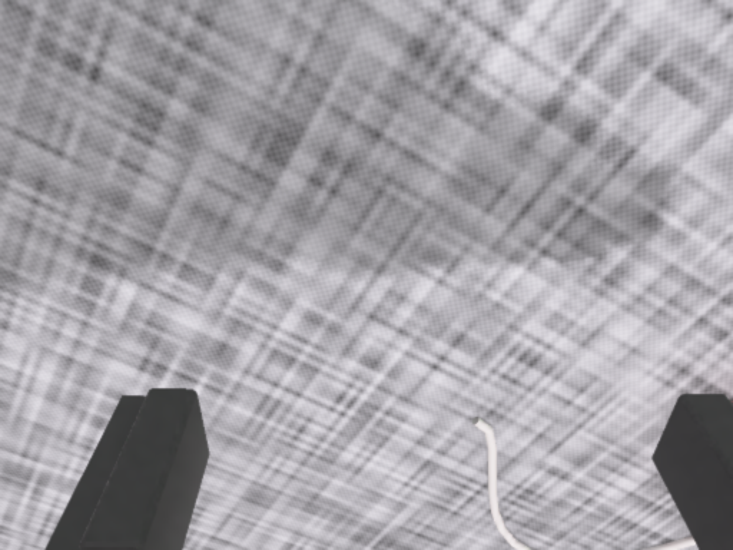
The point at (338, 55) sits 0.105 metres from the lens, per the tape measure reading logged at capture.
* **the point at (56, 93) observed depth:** 0.11 metres
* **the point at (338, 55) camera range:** 0.105 metres
